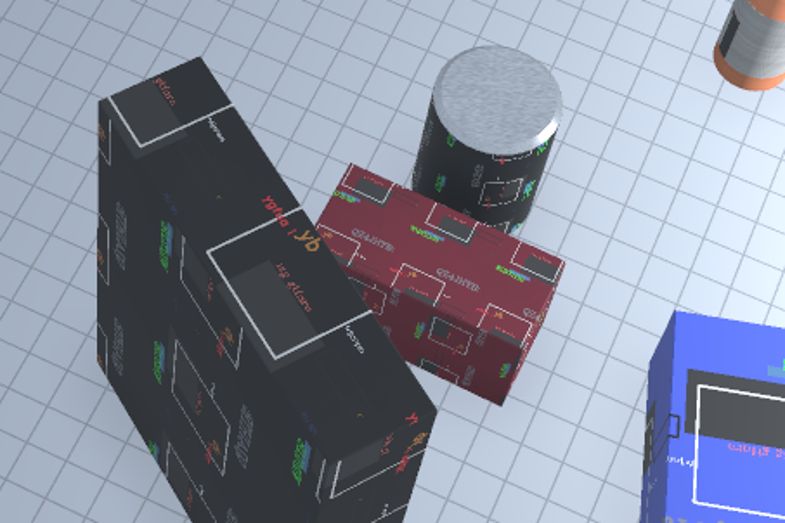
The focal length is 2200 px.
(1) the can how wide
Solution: The can: about 0.07 metres.
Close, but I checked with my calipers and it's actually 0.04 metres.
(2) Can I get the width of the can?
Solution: According to the information above, 0.04 metres.
